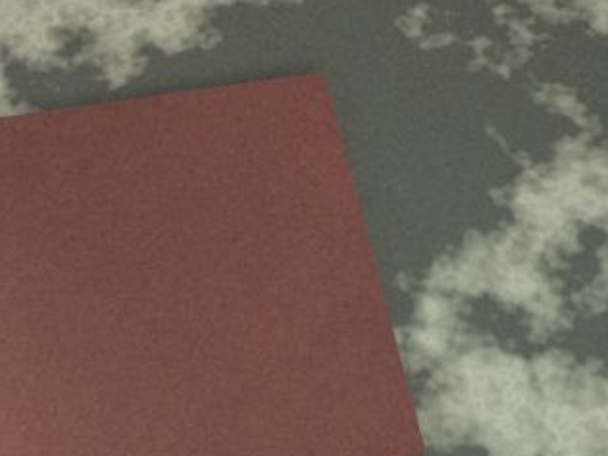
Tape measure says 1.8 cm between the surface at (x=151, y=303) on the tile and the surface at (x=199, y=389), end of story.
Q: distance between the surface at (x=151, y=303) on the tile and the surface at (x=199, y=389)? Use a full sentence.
Between the surface at (x=151, y=303) on the tile and the surface at (x=199, y=389), the distance is 1.8 cm.
